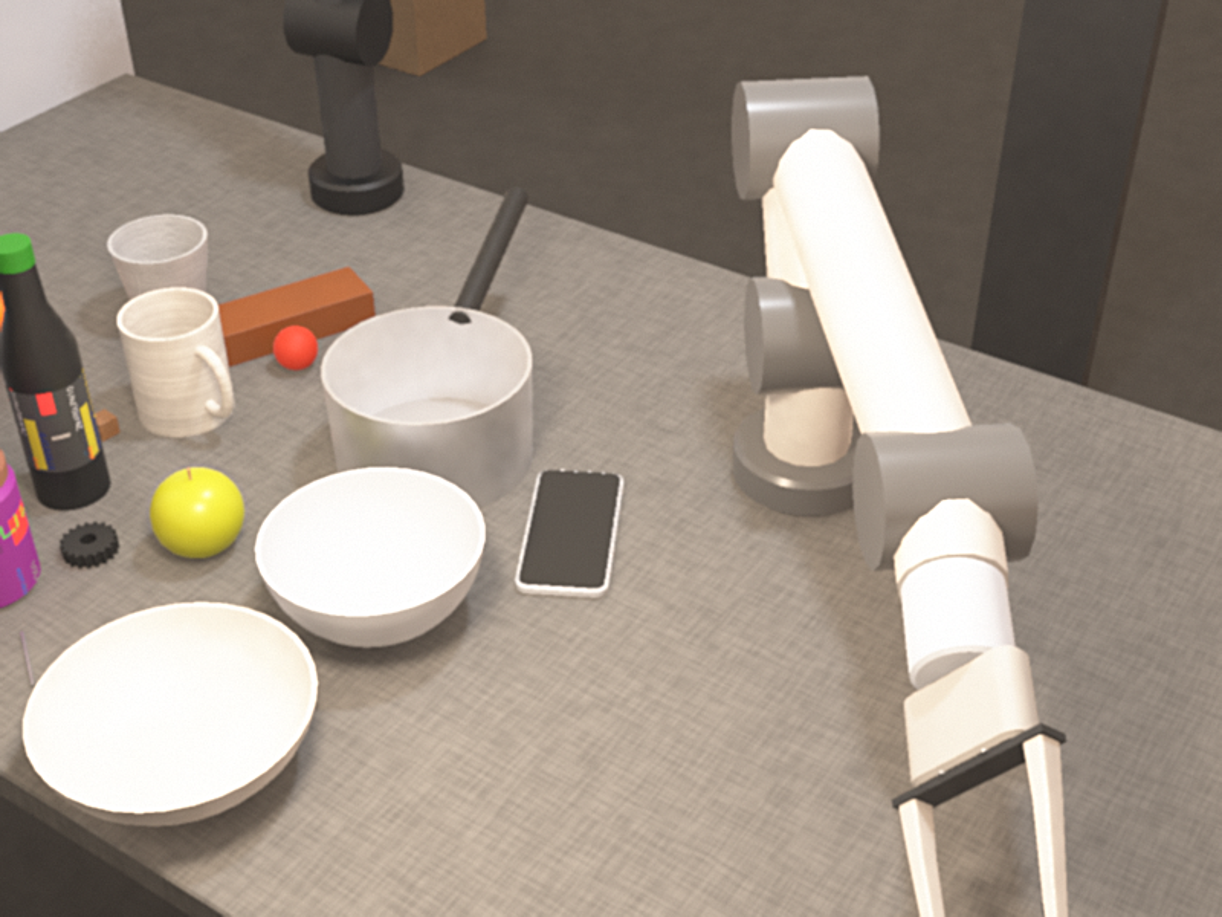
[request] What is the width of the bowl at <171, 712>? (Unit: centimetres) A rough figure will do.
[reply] 19 cm
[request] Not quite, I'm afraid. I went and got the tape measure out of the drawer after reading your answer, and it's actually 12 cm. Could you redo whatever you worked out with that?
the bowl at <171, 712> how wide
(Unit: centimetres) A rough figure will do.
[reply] 12 cm
